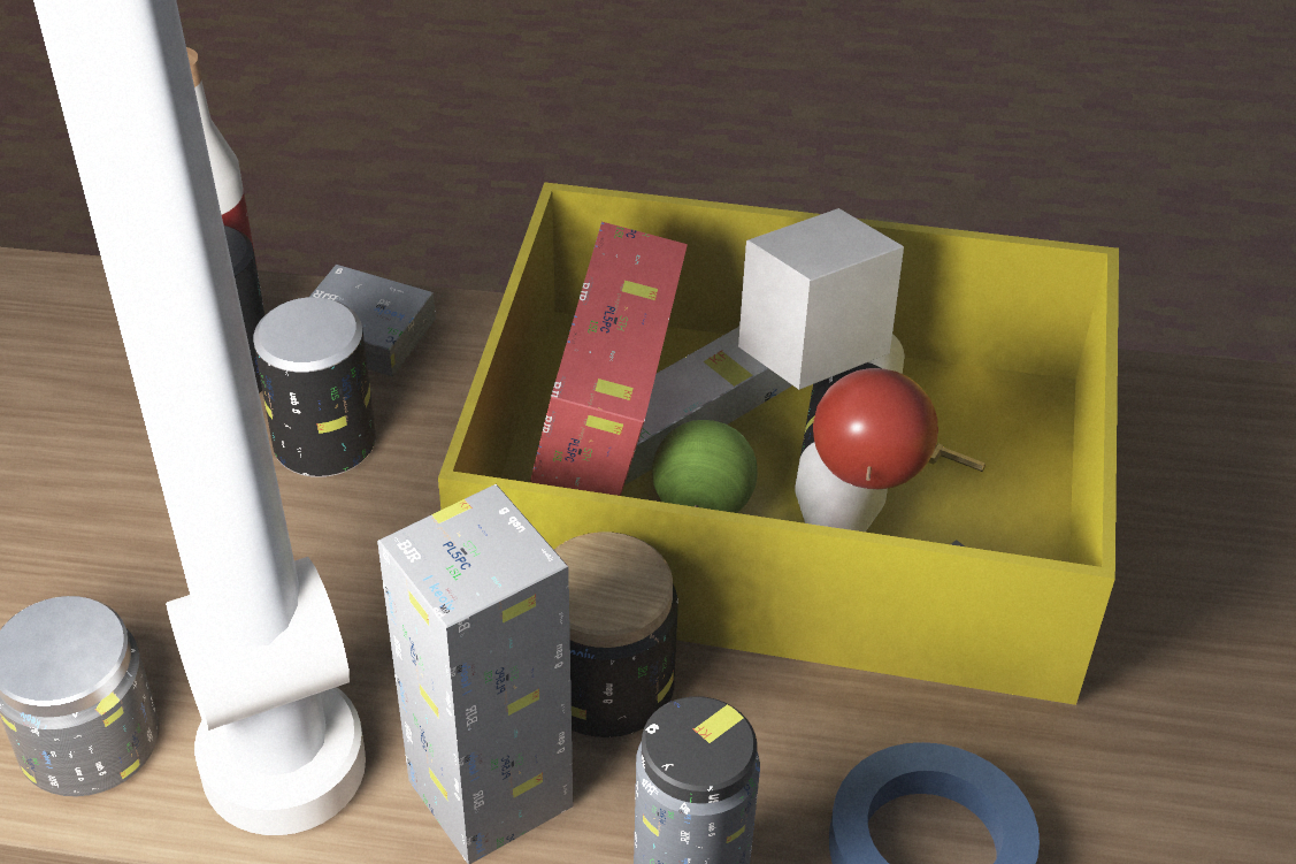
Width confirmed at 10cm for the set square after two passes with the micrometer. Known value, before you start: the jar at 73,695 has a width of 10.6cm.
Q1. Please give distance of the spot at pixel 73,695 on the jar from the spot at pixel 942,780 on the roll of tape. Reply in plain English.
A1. Measured point to point, the spot at pixel 73,695 on the jar and the spot at pixel 942,780 on the roll of tape are 63cm apart.

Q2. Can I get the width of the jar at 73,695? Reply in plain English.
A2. The jar at 73,695 measures 10.6cm across.

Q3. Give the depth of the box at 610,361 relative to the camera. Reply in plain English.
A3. The box at 610,361 has a depth from the camera of 145cm.

